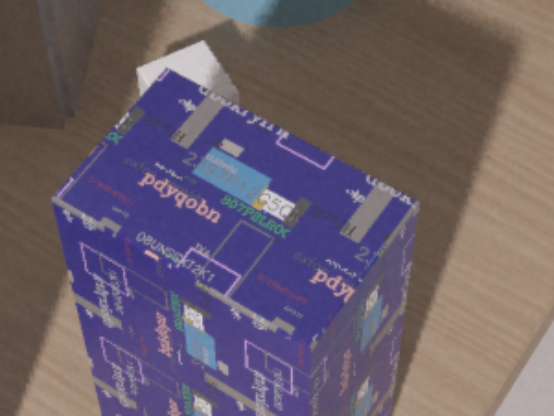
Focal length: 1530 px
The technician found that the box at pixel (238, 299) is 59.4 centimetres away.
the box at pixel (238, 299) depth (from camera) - 59.4 centimetres
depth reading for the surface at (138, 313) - 65.9 centimetres
